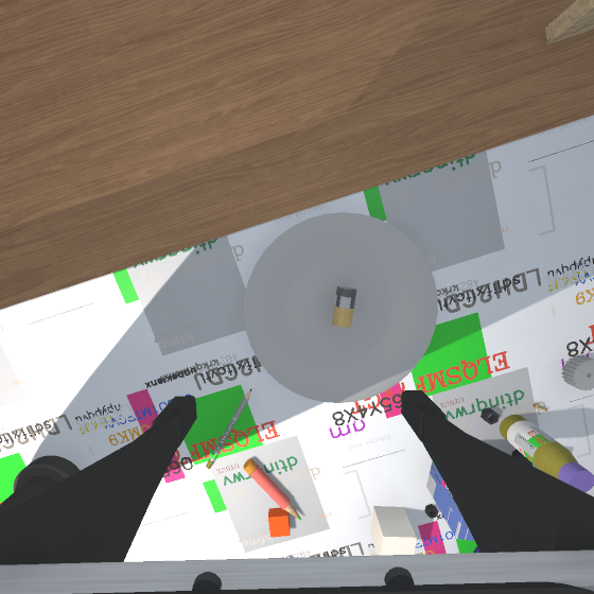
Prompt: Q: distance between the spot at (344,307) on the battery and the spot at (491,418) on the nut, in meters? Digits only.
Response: 0.287

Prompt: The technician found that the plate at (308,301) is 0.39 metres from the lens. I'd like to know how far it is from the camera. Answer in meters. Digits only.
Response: 0.39

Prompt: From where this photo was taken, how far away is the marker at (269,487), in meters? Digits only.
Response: 0.424

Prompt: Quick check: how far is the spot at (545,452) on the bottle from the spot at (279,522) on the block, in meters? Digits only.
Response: 0.386

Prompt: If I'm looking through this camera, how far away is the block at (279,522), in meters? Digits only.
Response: 0.434

